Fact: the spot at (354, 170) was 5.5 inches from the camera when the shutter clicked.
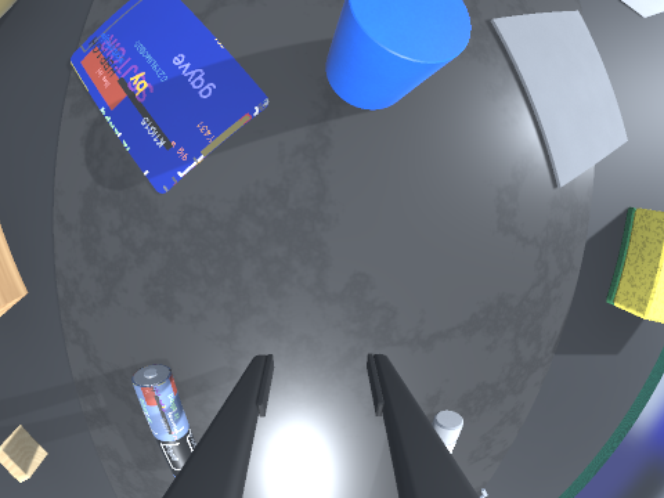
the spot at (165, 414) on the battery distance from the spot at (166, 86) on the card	6.5 inches.
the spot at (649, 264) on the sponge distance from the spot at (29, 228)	16.6 inches.
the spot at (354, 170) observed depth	5.5 inches.
